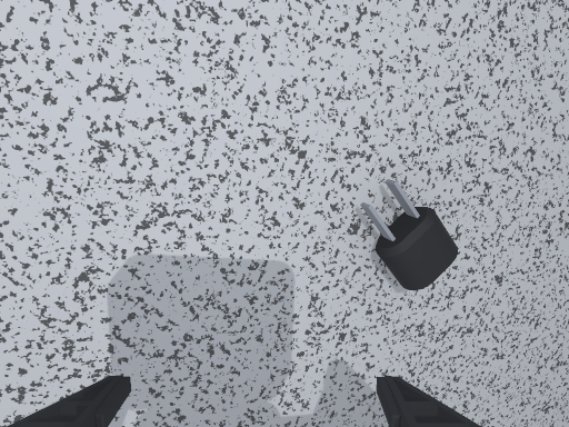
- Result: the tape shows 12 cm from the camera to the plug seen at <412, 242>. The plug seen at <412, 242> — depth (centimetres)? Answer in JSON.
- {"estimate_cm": 12}
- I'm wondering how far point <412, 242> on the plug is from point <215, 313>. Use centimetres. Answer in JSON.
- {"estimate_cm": 6.4}
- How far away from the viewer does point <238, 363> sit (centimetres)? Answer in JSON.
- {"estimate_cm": 12.6}
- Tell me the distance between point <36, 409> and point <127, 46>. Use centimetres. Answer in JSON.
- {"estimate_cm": 10}
